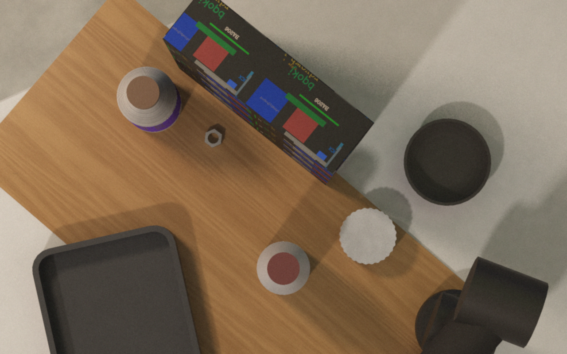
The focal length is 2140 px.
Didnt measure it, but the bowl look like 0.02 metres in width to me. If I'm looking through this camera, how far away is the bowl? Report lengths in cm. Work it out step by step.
Physical size ≈ 8.5 cm
Edges: (403, 162), (491, 162)
Apparent size = 491 - 403 = 88 px
Depth = focal length × physical size / apparent size = 2140 × 8.5 / 88 = 206.7 cm
